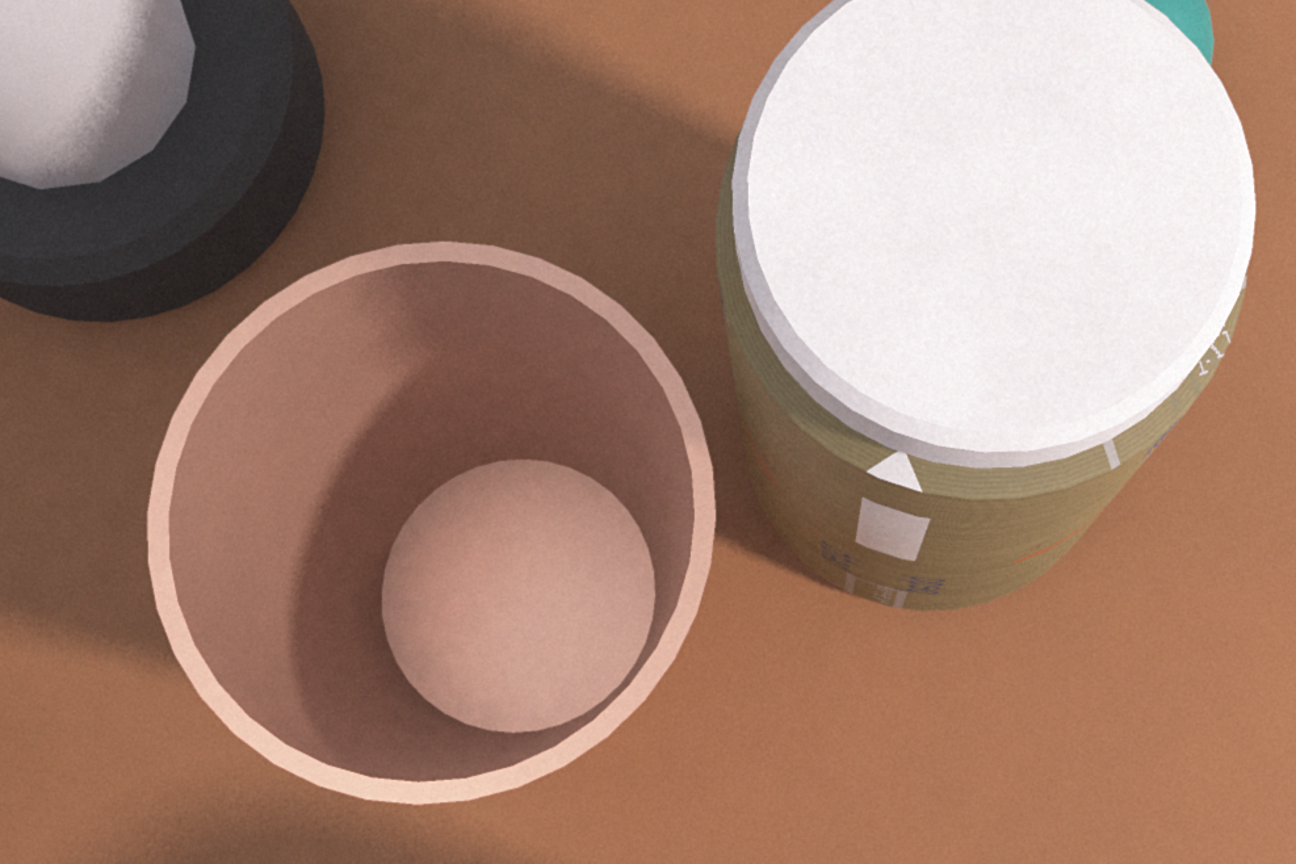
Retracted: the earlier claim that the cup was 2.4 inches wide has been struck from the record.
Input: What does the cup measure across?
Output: about 3.2 inches
